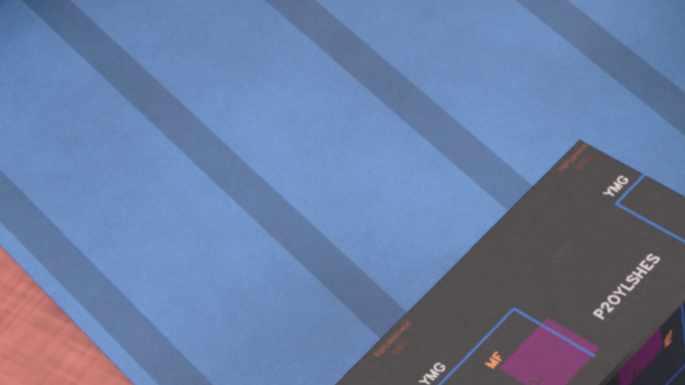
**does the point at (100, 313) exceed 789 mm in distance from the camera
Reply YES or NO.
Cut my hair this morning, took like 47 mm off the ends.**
NO

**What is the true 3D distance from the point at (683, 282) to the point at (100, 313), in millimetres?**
144

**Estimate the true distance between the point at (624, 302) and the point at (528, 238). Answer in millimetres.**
27

